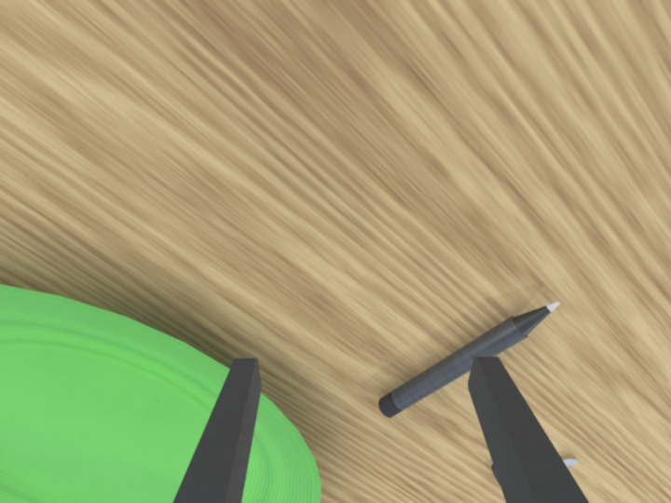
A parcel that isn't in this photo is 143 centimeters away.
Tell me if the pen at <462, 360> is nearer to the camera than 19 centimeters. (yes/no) yes
